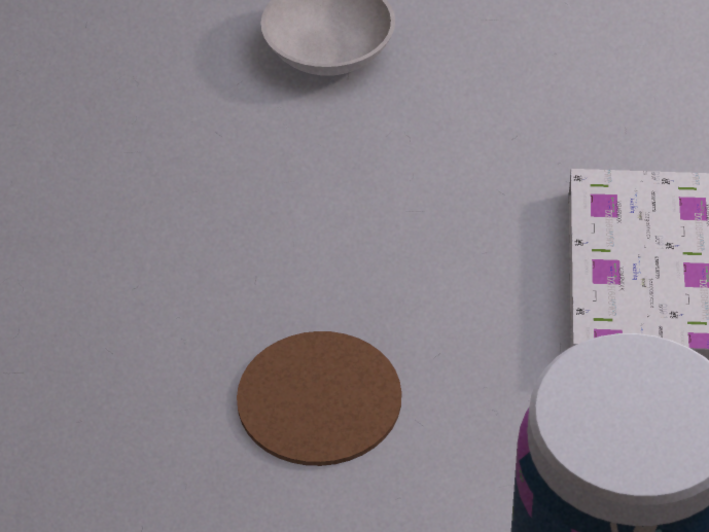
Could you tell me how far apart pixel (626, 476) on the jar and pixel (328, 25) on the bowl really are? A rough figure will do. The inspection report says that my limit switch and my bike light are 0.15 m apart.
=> They're about 0.78 m apart.
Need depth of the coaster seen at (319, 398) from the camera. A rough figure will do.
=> Roughly 1.11 m.
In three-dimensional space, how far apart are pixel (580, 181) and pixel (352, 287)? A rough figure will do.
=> About 0.16 m.
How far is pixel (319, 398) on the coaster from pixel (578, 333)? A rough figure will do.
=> Around 0.15 m, point to point.
